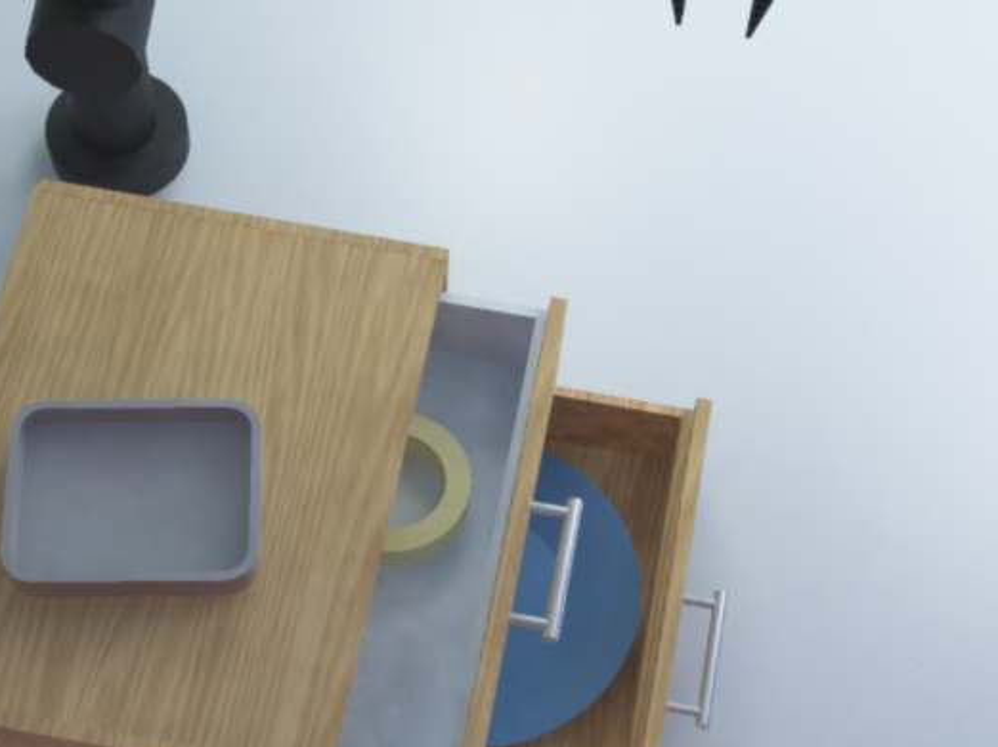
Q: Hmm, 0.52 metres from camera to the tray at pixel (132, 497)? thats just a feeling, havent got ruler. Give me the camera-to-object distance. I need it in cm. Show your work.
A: Physical span ≈ 16.3 cm
Endpoints: (6, 497), (260, 497)
Span in pixels = 260 - 6 = 254 px
Focal length ≈ 2120 px
Distance from the camera = focal length * physical span / span in pixels = 2120 * 16.3 / 254 = 136.0 cm
